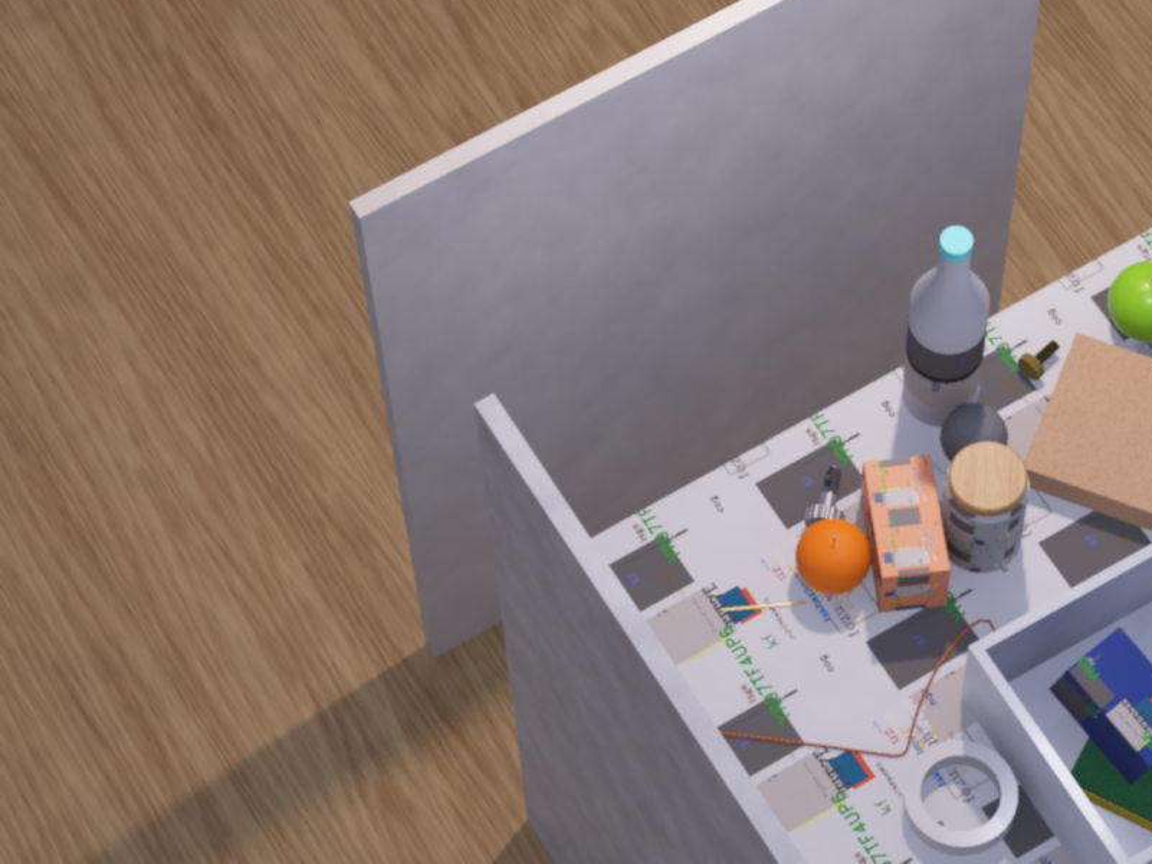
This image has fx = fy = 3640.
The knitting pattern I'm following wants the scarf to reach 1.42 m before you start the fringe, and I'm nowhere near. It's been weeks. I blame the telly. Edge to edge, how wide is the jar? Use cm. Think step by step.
Distance from the camera ≈ 344.4 cm
Opposite edges: (942, 500), (1025, 513)
Size in pixels = sqrt((1025 - 942)^2 + (513 - 500)^2) = 84 px
Actual size = distance from the camera * size in pixels / focal length = 344.4 * 84 / 3640 = 7.9 cm
